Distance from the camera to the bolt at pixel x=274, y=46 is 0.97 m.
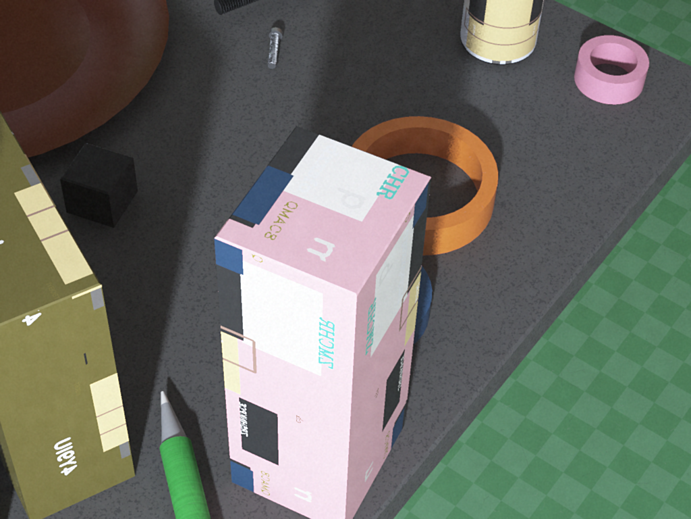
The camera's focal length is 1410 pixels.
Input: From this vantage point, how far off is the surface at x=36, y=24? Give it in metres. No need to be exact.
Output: 0.98
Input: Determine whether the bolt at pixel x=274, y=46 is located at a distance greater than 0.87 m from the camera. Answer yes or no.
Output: yes
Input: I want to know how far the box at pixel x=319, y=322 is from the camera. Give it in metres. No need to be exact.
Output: 0.61
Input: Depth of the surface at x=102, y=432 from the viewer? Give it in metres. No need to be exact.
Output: 0.72
